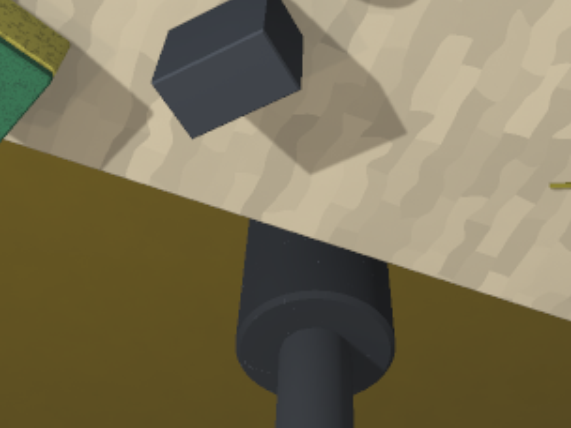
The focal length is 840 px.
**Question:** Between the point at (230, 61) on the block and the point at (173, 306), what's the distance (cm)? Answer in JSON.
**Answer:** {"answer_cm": 105.8}

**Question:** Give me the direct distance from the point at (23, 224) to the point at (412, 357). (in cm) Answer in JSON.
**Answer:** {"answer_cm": 65.5}

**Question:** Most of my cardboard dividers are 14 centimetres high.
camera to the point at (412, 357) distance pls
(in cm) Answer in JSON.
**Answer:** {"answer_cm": 141.1}

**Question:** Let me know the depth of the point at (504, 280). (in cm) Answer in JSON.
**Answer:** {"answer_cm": 46.4}

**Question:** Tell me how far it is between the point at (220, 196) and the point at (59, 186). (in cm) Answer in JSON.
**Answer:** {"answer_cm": 83}

